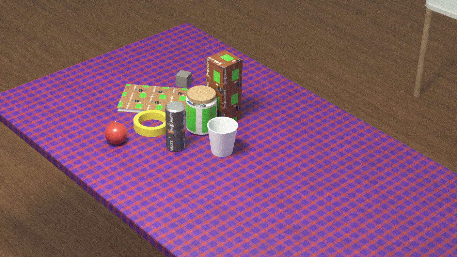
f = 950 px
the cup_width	0.2 ft
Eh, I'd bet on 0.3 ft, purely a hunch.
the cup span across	0.2 ft
